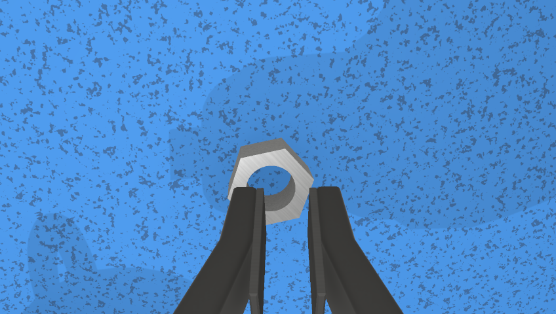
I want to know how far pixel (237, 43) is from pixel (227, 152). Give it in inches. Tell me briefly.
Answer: The straight-line distance between pixel (237, 43) and pixel (227, 152) is 1.5 inches.
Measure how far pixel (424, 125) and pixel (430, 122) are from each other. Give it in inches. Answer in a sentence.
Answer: Measured in 3D, the distance from pixel (424, 125) to pixel (430, 122) is 0.1 inches.
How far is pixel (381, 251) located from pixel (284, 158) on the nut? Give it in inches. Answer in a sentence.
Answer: The straight-line distance between pixel (284, 158) on the nut and pixel (381, 251) is 2.5 inches.
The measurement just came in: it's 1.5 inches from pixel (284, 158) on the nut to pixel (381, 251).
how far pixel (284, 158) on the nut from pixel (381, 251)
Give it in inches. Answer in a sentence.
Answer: The vector from pixel (284, 158) on the nut to pixel (381, 251) has a length of 1.5 inches.
